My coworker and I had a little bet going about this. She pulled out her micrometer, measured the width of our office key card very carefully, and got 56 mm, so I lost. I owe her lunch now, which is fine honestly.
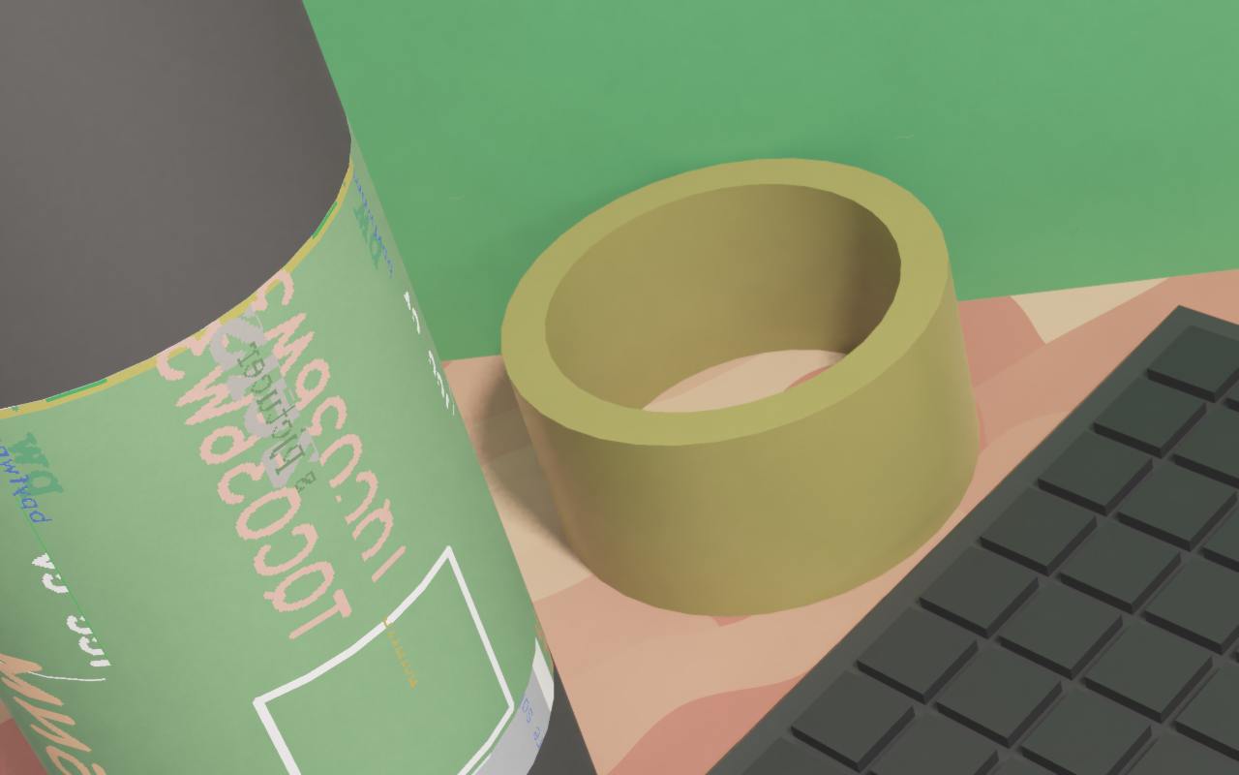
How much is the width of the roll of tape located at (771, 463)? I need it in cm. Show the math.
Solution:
Distance from the camera ≈ 43.8 cm
Opposite edges: (537, 455), (959, 321)
Size in pixels = sqrt((959 - 537)^2 + (455 - 321)^2) = 443 px
Focal length ≈ 2130 px
Actual size = distance from the camera * size in pixels / focal length = 43.8 * 443 / 2130 = 9.1 cm
